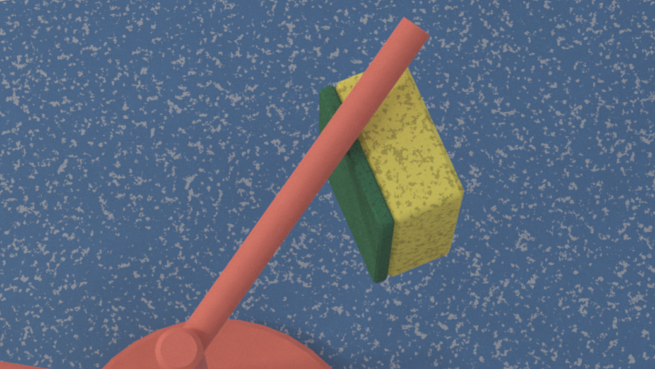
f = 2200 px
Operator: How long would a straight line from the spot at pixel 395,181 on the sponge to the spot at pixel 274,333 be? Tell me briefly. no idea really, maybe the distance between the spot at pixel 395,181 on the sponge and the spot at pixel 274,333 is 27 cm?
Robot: Around 31.7 cm.
